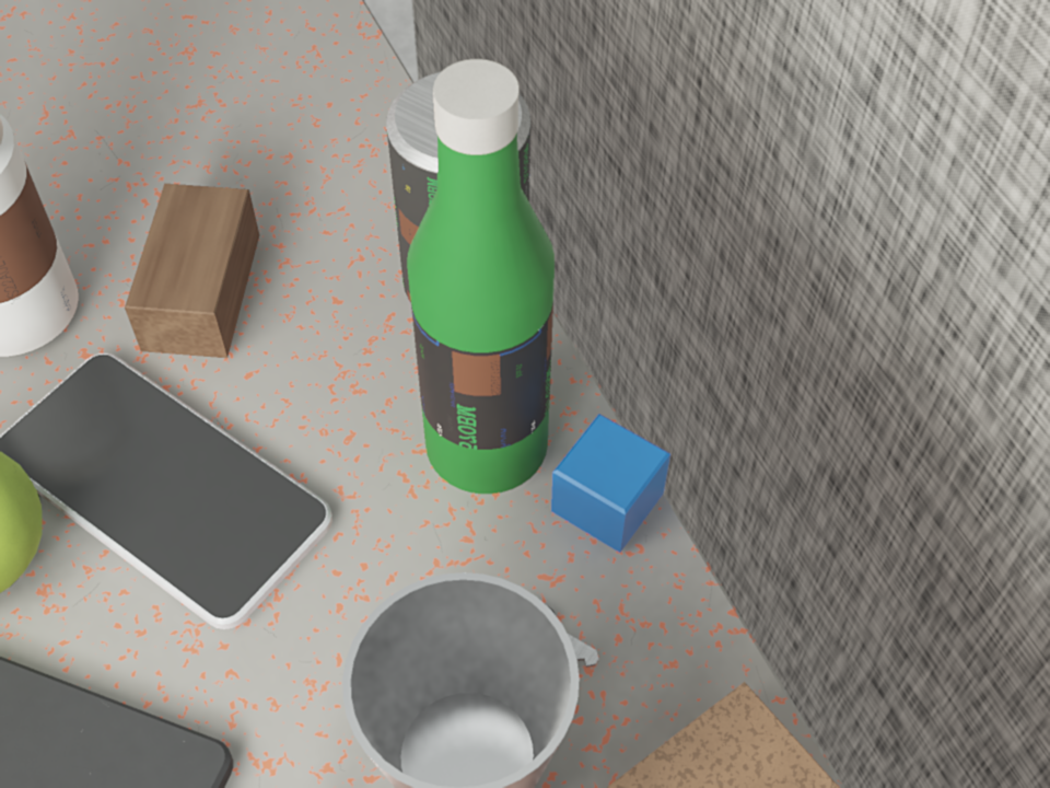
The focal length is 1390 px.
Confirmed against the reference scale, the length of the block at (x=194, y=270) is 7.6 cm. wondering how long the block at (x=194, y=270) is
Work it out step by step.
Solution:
True span = 7.6 cm (given)
There's nothing to calculate: the length is 7.6 cm.
